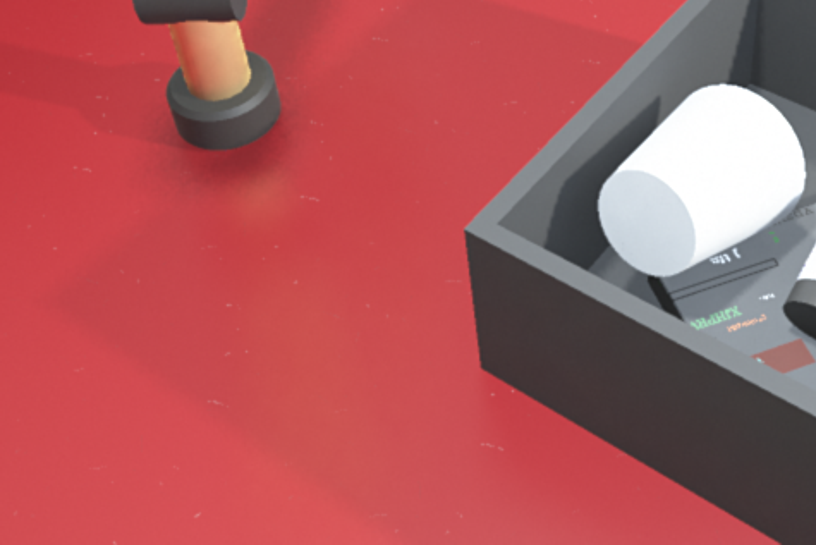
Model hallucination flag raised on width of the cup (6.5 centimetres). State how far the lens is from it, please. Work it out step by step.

Actual span ≈ 7.7 cm
Edges: (651, 135), (750, 235)
Span in the image = sqrt((750 - 651)^2 + (235 - 135)^2) = 141 px
Focal length ≈ 1320 px
Depth = focal length * actual span / span in the image = 1320 * 7.7 / 141 = 72.1 cm
